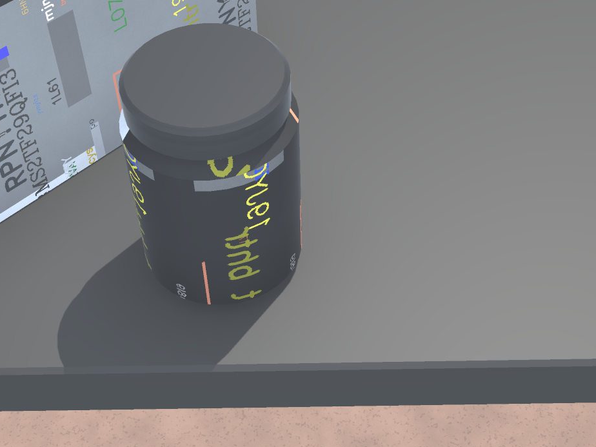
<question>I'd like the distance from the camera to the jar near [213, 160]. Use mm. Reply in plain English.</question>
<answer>339 mm or so.</answer>
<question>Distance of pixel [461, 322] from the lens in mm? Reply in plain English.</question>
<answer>The depth is 391 mm.</answer>
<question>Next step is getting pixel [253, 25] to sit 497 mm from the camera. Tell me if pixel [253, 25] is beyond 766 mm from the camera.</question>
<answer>no</answer>
